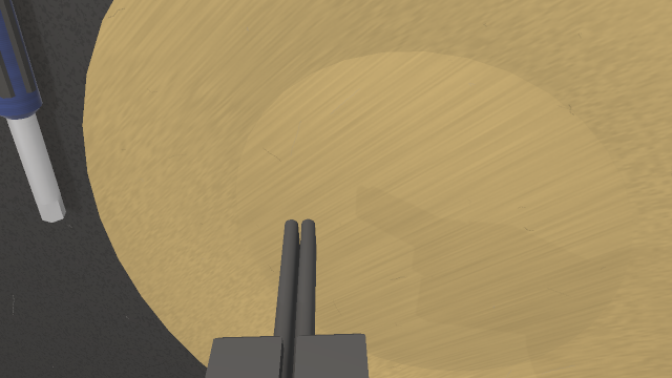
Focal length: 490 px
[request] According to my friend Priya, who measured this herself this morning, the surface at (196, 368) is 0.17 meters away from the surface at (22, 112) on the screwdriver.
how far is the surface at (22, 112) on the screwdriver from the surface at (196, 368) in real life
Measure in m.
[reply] 0.17 meters.
